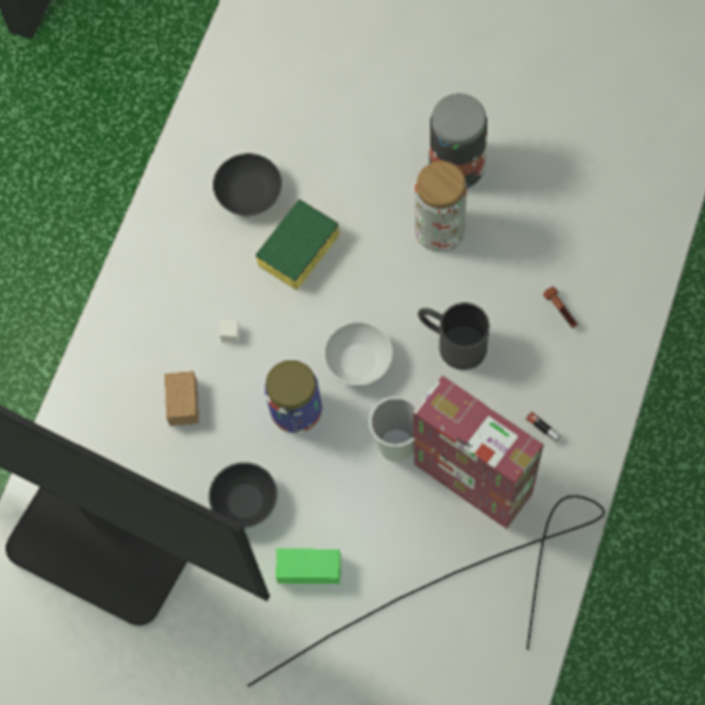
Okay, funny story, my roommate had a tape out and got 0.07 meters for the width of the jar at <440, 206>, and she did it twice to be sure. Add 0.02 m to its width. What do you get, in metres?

0.09 m

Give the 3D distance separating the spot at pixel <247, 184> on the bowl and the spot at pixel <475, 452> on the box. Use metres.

0.63 m

